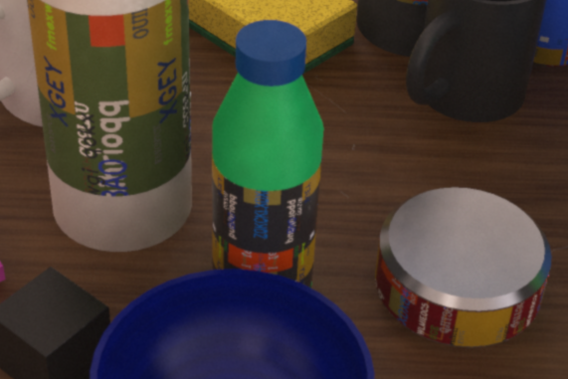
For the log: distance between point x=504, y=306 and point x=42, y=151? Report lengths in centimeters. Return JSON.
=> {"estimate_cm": 27.9}
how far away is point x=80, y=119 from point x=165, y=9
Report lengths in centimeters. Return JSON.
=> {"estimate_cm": 7.2}
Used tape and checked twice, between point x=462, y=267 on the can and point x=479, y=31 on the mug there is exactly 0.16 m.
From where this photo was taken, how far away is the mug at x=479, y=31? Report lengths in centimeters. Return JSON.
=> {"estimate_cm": 69.3}
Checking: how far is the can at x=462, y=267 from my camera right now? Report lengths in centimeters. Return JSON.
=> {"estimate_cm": 60}
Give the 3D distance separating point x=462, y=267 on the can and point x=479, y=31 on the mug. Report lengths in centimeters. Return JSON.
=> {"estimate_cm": 16}
